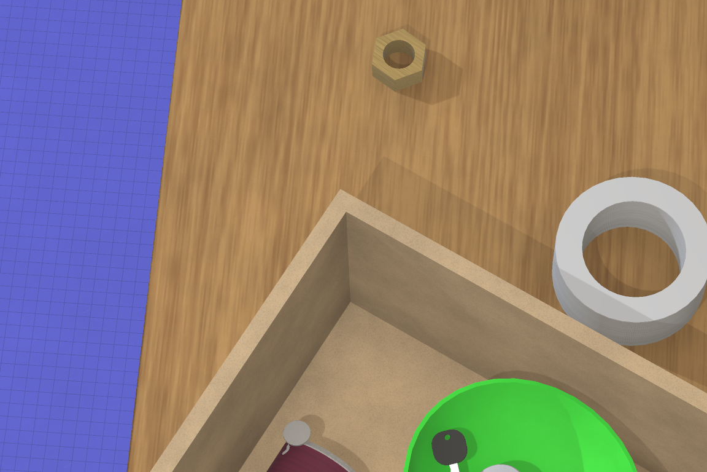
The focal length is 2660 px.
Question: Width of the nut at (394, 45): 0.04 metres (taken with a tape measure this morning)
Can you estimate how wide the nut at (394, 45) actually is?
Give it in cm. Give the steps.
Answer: Physical span = 4.0 cm (given)
There's nothing to calculate: the width is 4.0 cm.
